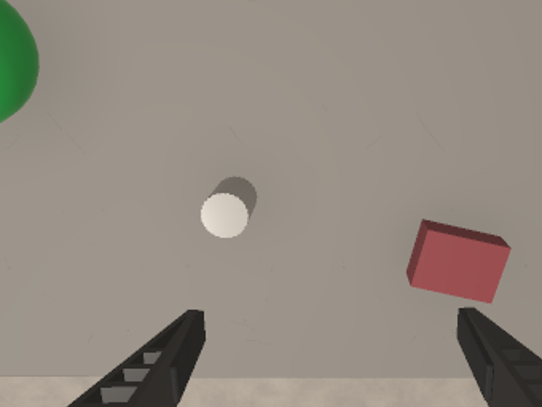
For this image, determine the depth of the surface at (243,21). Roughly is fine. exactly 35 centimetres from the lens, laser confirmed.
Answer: 35 centimetres.
